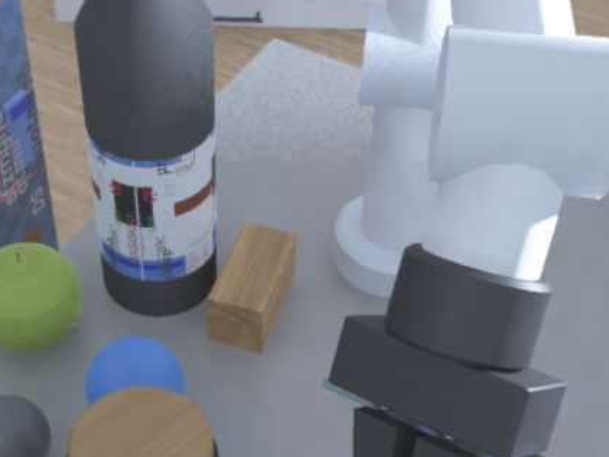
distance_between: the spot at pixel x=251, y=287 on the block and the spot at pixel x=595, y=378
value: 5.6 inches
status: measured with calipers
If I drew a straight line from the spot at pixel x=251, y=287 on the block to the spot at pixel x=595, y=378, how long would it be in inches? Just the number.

5.6

